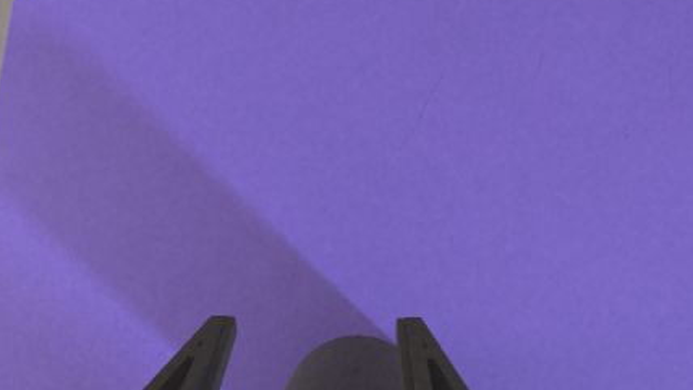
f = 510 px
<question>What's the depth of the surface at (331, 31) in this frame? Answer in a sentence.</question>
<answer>The surface at (331, 31) is at a depth of 262 millimetres.</answer>
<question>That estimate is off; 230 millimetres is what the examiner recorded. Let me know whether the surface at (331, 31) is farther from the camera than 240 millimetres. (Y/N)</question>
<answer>N</answer>
